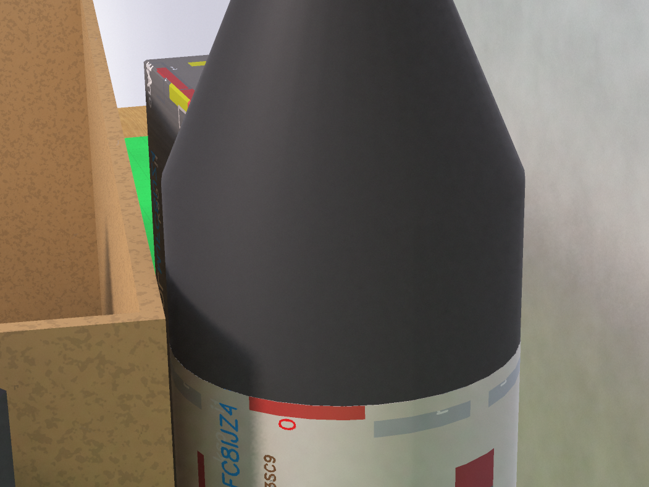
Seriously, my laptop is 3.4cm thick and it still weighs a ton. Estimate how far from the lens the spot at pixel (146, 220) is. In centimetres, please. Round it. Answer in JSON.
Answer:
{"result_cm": 88}
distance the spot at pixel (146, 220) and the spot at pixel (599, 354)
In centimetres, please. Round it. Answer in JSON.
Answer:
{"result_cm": 28}
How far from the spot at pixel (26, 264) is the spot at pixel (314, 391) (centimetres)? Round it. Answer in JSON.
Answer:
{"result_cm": 42}
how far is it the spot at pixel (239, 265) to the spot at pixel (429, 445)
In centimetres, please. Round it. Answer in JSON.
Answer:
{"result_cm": 5}
